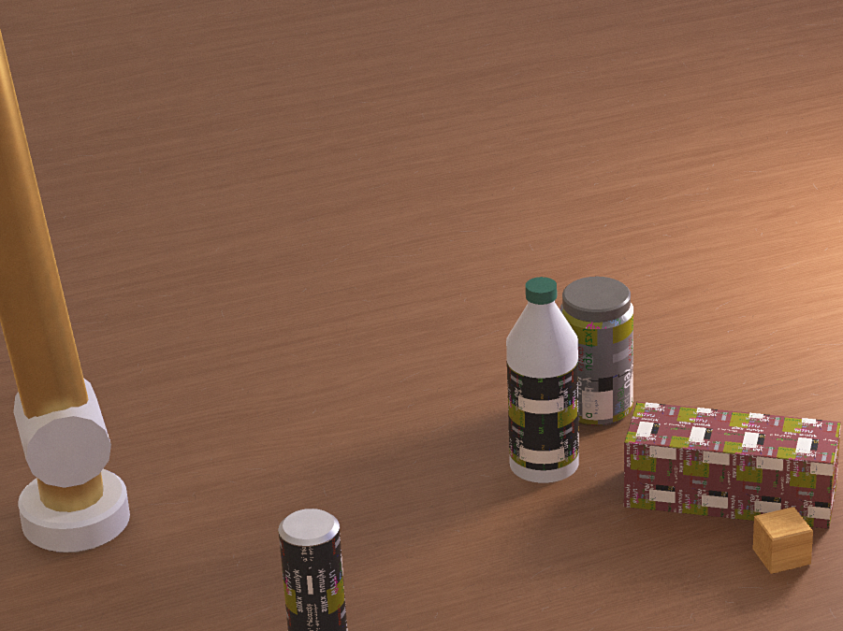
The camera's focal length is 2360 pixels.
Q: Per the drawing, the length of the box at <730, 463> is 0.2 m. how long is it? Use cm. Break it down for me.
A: Real size ≈ 20.0 cm (from the question)
Answer: 20.0 cm
